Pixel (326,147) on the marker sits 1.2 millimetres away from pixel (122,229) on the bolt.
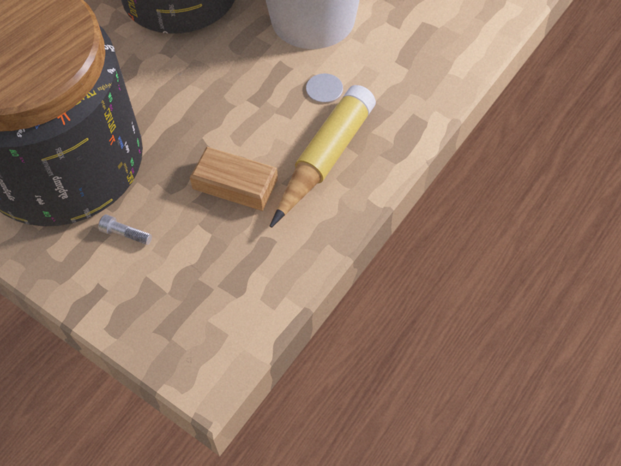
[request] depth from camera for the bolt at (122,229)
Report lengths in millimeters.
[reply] 434 millimetres
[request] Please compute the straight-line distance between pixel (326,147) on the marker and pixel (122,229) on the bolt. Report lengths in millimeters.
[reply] That 1.2 millimetres doesn't fit this picture. I'd estimate 114 millimetres.
